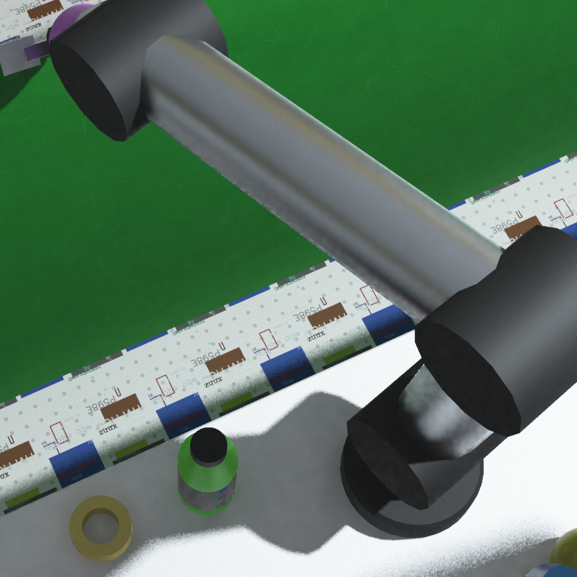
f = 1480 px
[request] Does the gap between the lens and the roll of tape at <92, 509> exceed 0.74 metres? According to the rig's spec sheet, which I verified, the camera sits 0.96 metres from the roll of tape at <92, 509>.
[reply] Yes
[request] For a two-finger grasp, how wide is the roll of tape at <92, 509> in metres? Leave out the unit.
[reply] 0.04
